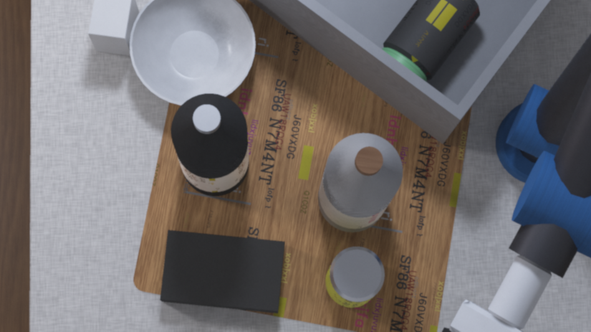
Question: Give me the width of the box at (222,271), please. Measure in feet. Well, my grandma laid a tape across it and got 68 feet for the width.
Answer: I think there's been a mix-up: it looks like 0.3 feet, not 68 feet.

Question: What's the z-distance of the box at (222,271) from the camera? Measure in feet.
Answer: approximately 6 feet

